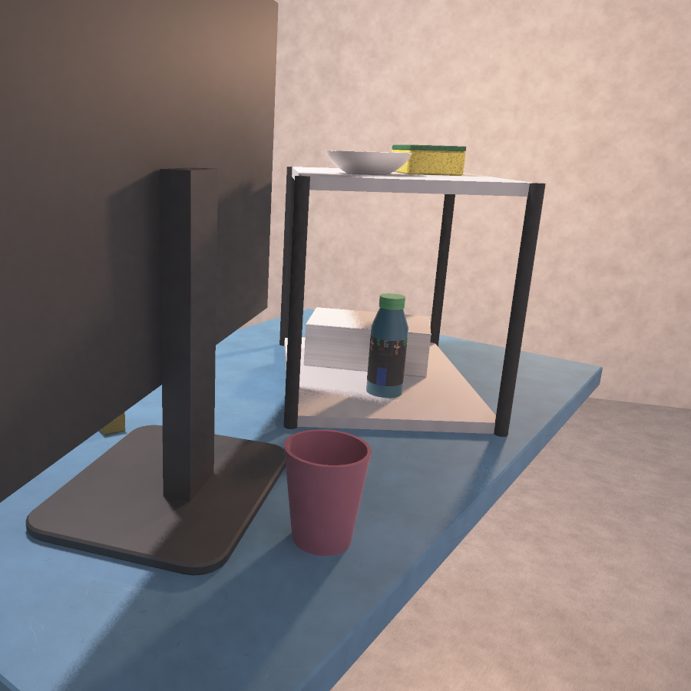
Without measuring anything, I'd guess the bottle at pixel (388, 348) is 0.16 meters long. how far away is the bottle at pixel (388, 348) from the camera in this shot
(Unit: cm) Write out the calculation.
Physical size ≈ 12.5 cm
Edge pixels: (383, 397), (392, 293)
Size in pixels = √((392 - 383)² + (397 - 293)²) = 104 px
Focal length ≈ 670 px
Depth = focal length × physical size / size in pixels = 670 × 12.5 / 104 = 80.5 cm
